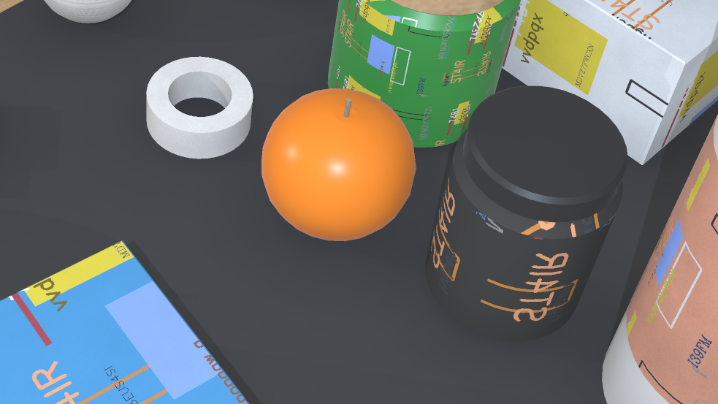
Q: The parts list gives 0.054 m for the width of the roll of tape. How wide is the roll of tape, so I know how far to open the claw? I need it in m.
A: 0.054 m.
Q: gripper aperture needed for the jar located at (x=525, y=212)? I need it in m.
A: 0.073 m.
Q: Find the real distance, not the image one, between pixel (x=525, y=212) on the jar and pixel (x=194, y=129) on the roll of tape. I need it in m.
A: 0.189 m.
